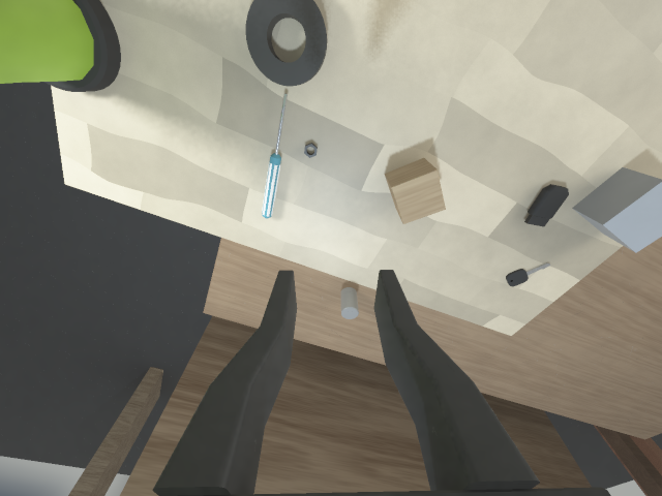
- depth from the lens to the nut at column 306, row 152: 0.276 m
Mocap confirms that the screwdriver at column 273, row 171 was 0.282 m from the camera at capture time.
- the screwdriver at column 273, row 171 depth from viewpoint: 0.282 m
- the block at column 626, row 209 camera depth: 0.267 m
